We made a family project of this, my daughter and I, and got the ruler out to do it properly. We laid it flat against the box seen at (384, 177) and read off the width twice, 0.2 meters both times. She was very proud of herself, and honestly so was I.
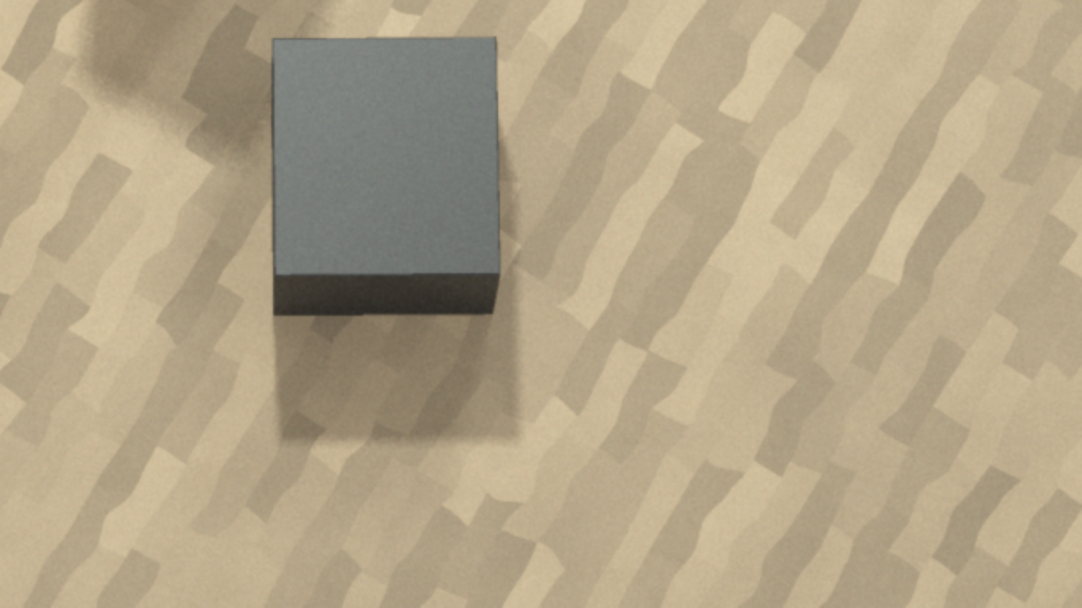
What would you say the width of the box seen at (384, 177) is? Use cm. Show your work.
Actual span = 20.0 cm, as given
So the width is 20.0 cm.
